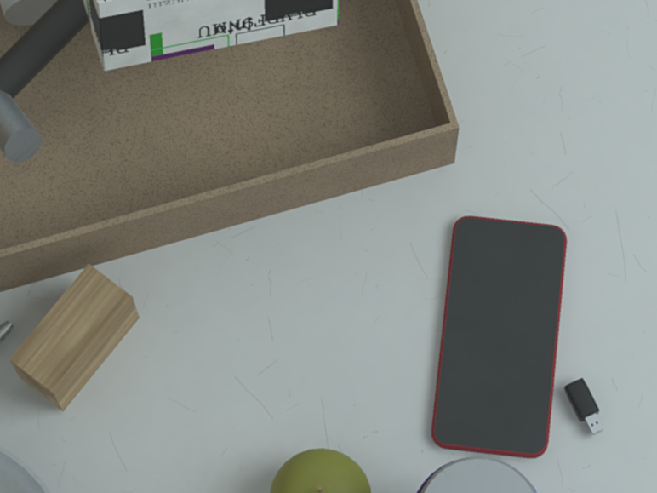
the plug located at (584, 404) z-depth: 1.6 meters.
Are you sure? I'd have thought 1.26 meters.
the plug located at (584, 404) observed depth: 1.6 meters.
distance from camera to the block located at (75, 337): 1.57 meters.
